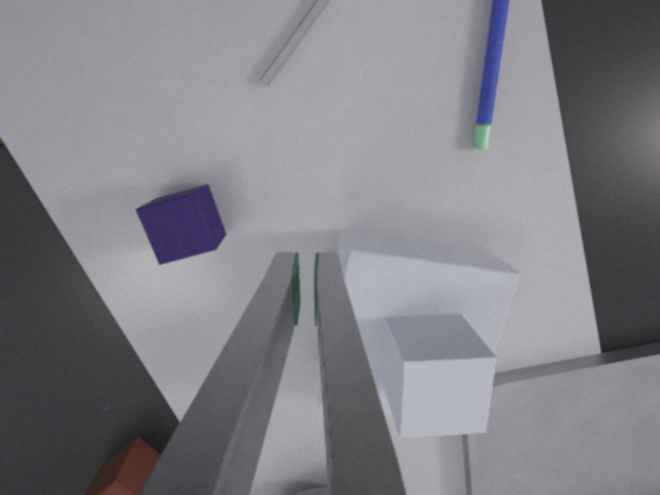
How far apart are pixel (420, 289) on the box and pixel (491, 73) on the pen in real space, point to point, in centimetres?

11

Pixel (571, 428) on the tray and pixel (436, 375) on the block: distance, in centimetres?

17.8

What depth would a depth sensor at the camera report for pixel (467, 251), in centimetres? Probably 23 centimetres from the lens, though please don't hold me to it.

21.7

